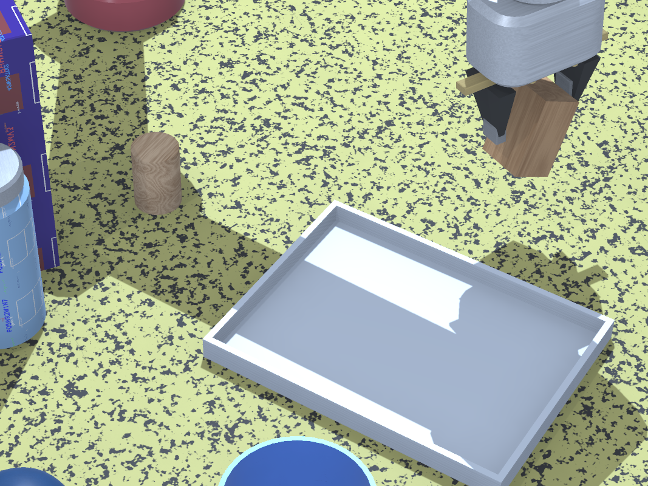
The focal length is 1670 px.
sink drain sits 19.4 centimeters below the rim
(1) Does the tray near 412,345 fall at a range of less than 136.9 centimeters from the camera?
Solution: yes
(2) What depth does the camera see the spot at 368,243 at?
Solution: 116.9 centimeters from the camera.
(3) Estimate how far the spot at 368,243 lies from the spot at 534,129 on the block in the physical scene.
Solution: Roughly 14.8 centimeters.
